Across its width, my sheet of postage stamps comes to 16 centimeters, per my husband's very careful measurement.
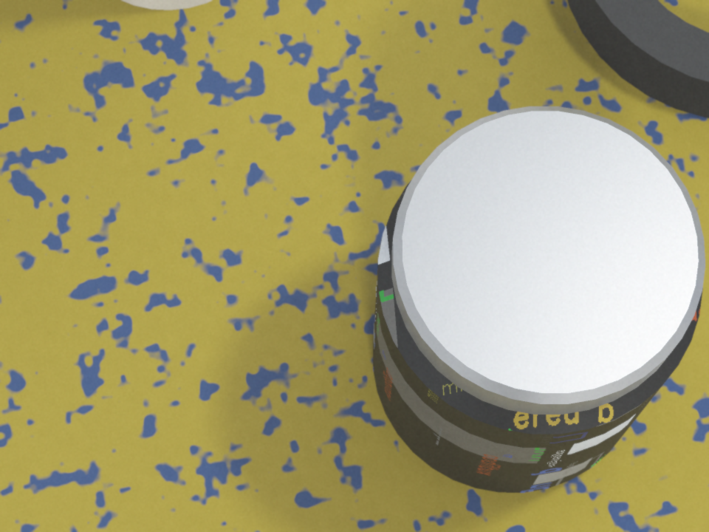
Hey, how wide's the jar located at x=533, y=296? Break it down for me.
Distance from the camera ≈ 38.6 cm
Opposite edges: (400, 195), (653, 395)
Apparent size = √((653 − 400)² + (395 − 195)²) = 323 px
Focal length ≈ 1700 px
Real size = distance from the camera × apparent size / focal length = 38.6 × 323 / 1700 = 7.3 cm
